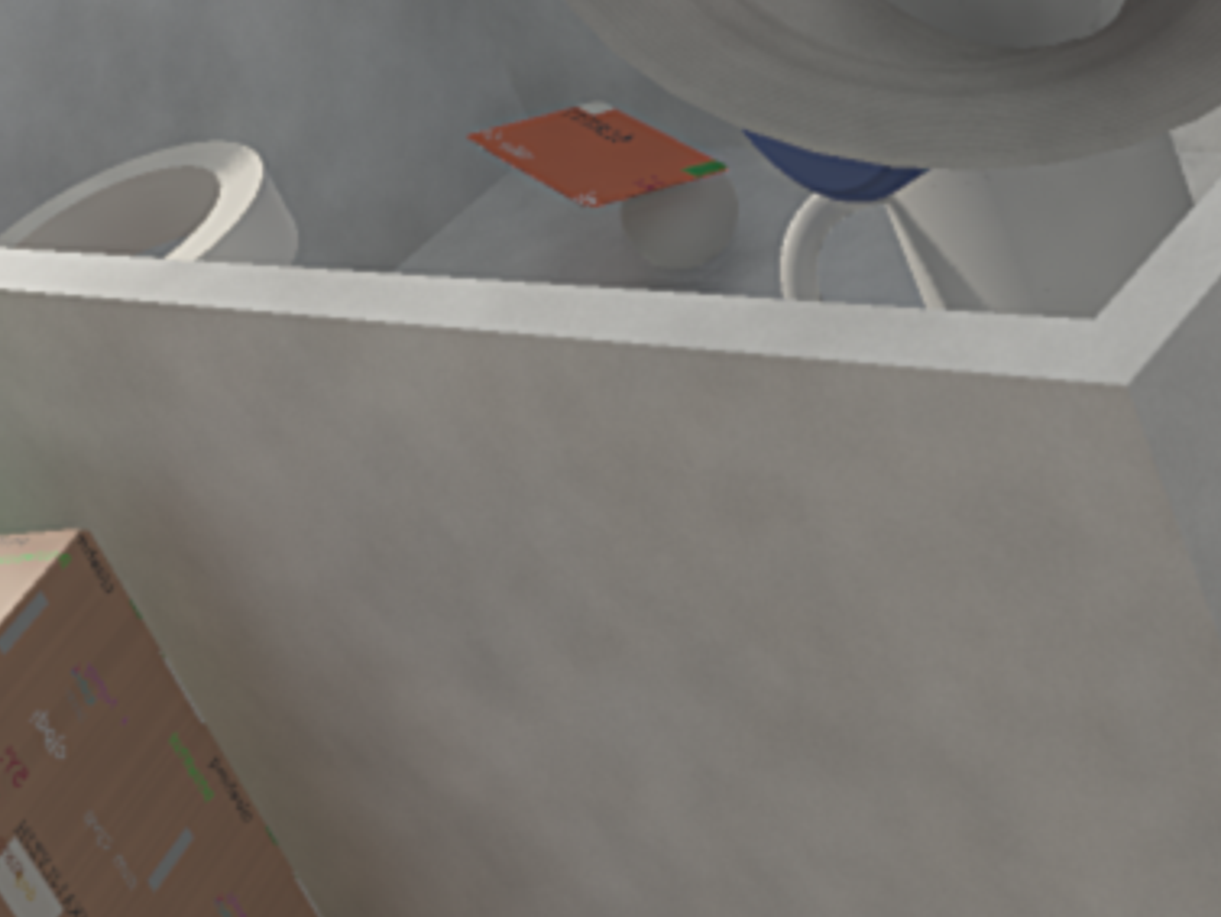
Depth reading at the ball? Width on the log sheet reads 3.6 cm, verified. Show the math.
Actual size ≈ 3.6 cm, as given
Endpoints: (630, 241), (736, 212)
Size in the image = √((736 - 630)² + (241 - 212)²) = 110 px
Focal length ≈ 2630 px
Depth = focal length × actual size / size in the image = 2630 × 3.6 / 110 = 86.1 cm
